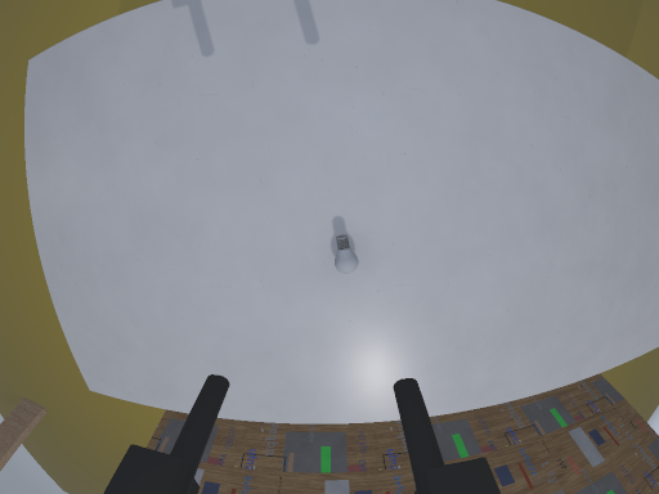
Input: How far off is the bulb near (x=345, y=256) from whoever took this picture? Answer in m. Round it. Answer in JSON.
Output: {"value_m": 0.28}
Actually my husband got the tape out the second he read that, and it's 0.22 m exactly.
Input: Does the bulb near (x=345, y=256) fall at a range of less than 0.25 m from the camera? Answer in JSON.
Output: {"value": true}
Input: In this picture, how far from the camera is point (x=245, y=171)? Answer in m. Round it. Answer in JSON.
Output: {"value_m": 0.22}
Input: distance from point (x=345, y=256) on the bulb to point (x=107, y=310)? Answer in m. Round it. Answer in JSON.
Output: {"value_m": 0.25}
